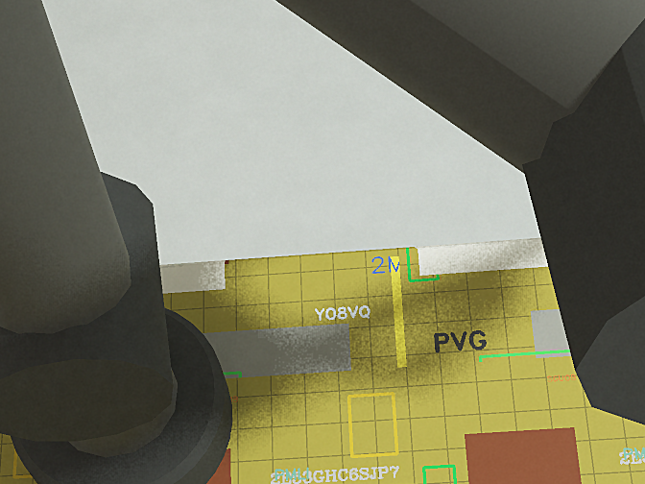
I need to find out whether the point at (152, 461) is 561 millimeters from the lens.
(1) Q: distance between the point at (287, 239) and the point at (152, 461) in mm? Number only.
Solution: 1120
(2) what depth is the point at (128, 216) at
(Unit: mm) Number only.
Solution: 577
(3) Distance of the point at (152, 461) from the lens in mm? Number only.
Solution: 645
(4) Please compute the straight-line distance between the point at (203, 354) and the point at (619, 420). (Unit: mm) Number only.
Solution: 190
